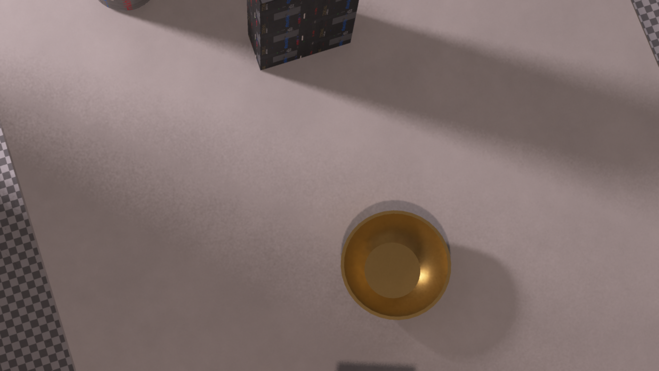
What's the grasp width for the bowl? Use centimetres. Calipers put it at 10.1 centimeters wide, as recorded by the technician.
10.1 cm

